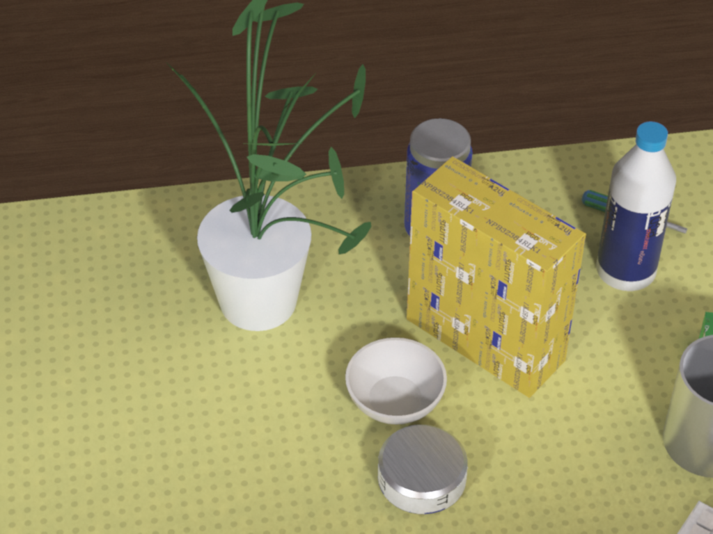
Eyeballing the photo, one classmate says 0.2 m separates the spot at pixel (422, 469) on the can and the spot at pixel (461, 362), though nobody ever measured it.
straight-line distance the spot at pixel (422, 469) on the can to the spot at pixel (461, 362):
0.17 m
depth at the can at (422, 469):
1.6 m
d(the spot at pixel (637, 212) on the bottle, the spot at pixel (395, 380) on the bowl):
0.3 m
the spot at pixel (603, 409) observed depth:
1.69 m
